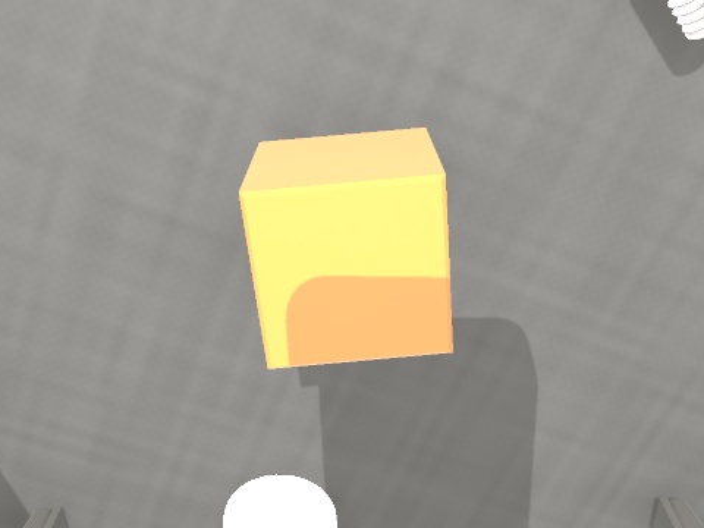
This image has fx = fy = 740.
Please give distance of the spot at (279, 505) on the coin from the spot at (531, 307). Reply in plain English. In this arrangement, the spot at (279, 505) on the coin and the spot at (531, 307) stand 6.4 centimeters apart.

Measured point to point, the spot at (279, 505) on the coin and the spot at (531, 307) are 6.4 centimeters apart.

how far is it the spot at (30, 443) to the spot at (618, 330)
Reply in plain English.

The segment joining the spot at (30, 443) and the spot at (618, 330) has a length of 11.4 centimeters.

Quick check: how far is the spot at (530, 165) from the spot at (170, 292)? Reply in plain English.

The distance from the spot at (530, 165) to the spot at (170, 292) is 6.6 centimeters.

